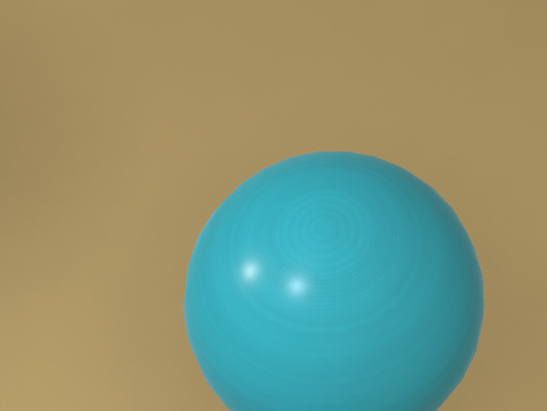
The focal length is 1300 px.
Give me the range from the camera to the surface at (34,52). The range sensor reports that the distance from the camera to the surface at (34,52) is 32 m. It looks closer to 32 cm, so I'd double-check that 32 m.
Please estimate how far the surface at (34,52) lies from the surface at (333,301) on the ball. 13.3 cm
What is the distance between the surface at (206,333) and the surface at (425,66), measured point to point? 10.5 cm
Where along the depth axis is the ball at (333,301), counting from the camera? 21.9 cm
